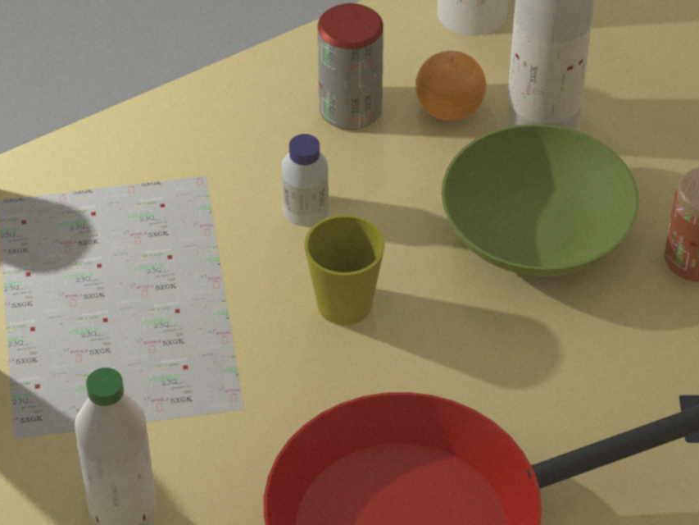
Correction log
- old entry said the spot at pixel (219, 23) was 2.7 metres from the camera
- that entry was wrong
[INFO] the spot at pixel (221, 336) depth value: 1.98 metres
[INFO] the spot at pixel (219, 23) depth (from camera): 3.34 metres
